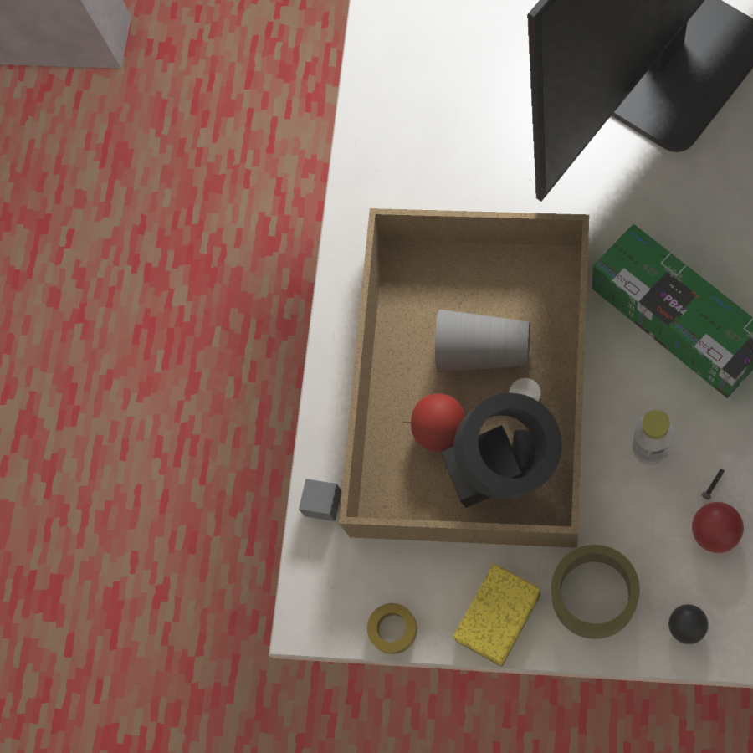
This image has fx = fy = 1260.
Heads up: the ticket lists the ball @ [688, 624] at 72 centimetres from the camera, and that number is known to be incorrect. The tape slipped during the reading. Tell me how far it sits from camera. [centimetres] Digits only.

135

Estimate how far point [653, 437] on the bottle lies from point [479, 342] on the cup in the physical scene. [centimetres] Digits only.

23

